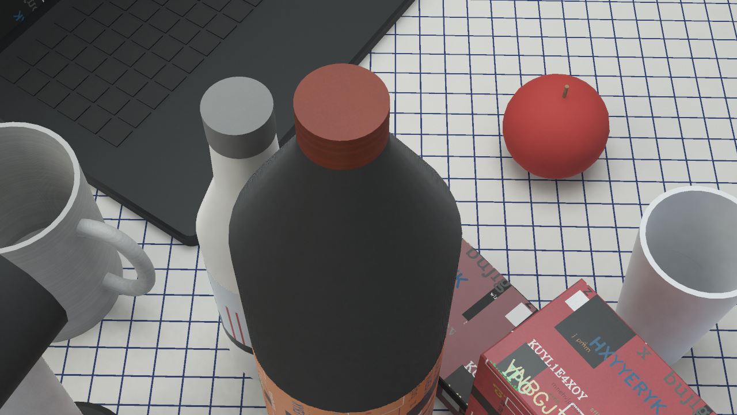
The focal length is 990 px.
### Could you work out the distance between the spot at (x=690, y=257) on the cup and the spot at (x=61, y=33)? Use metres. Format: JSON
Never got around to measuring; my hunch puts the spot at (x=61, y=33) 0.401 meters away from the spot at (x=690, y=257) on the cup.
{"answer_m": 0.456}

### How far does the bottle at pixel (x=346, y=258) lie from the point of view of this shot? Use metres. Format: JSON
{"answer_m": 0.332}

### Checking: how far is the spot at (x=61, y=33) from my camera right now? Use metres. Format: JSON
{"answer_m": 0.709}

